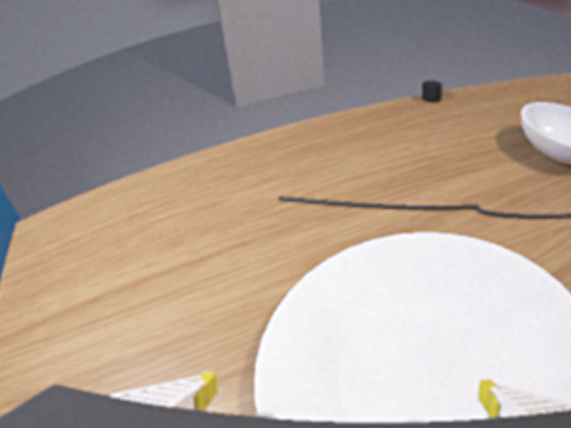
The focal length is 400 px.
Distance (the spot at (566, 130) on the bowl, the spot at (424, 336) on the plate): 30 cm
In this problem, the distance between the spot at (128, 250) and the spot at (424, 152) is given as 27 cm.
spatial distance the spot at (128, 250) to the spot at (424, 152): 27 cm
